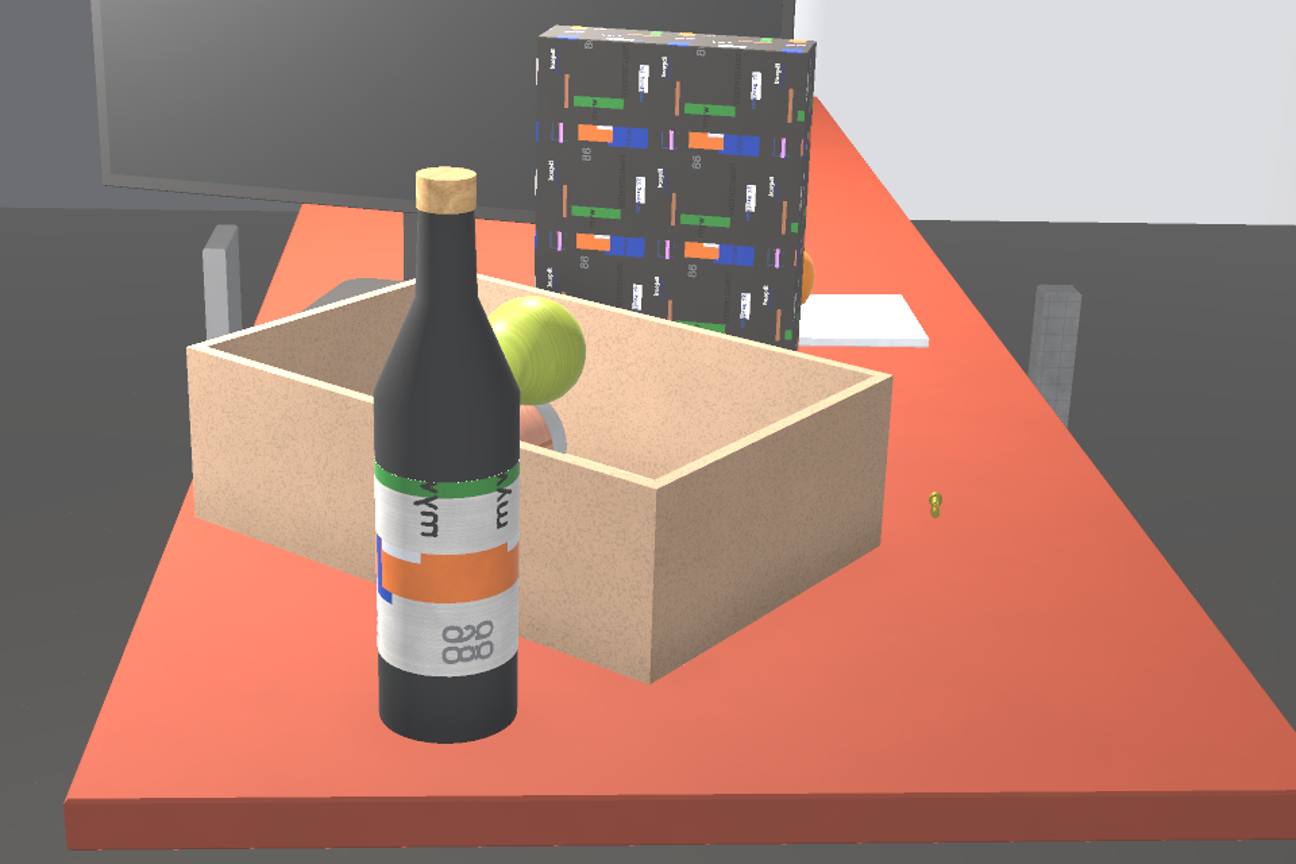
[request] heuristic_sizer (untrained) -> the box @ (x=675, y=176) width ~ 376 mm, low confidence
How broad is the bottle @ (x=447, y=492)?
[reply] approximately 74 mm
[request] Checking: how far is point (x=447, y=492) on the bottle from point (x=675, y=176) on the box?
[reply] approximately 470 mm
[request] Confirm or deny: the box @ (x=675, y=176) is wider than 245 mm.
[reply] no
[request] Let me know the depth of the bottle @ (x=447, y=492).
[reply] approximately 1020 mm
